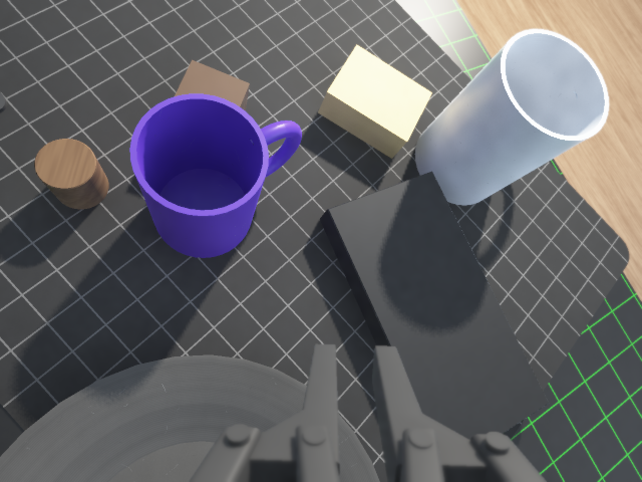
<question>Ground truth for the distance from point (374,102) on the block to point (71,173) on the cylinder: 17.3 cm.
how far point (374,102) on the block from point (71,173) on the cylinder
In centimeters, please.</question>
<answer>17.3</answer>
